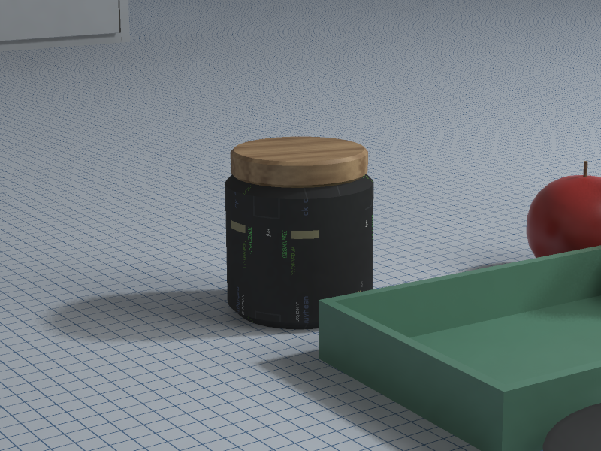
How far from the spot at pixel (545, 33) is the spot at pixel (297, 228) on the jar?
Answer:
~169.5 cm.
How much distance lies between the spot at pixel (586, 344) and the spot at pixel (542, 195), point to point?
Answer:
~14.3 cm.
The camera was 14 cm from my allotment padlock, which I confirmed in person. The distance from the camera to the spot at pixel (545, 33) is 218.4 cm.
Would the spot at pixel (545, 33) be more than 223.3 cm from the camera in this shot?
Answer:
No.
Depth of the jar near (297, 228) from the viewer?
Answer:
~66 cm.
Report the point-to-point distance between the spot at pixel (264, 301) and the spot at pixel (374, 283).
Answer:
~10.8 cm.
